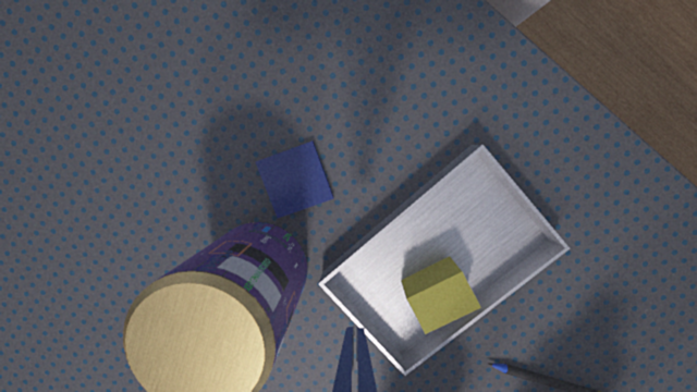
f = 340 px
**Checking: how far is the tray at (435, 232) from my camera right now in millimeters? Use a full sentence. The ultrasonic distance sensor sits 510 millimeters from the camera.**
Measured from the camera, the tray at (435, 232) is 254 millimeters away.

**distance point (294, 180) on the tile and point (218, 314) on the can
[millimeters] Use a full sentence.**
Measured in 3D, the distance from point (294, 180) on the tile to point (218, 314) on the can is 117 millimeters.

